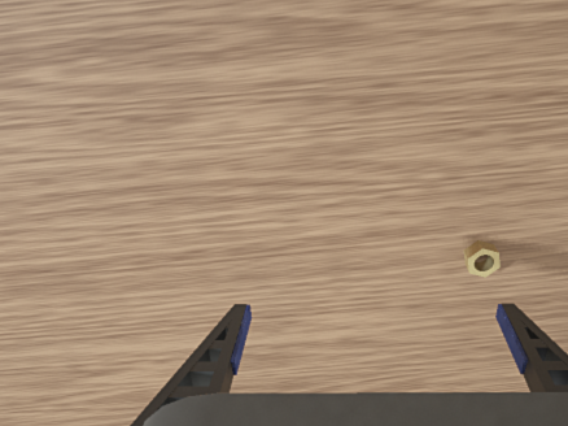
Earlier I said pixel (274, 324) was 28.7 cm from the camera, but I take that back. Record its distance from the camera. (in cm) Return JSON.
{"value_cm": 25.9}

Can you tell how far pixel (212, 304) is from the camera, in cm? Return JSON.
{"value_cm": 25.6}

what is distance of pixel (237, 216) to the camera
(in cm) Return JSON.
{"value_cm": 22.8}

